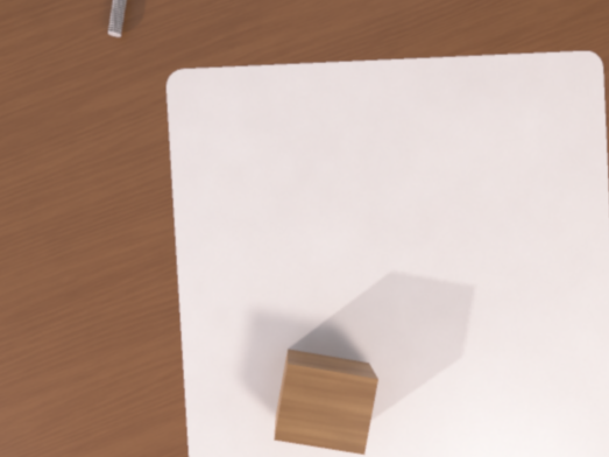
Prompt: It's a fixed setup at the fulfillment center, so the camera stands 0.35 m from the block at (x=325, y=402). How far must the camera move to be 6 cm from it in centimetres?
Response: 29 cm

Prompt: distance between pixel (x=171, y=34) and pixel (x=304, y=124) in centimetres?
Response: 10.1 cm

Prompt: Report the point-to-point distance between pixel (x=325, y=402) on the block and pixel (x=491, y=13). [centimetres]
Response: 26.8 cm

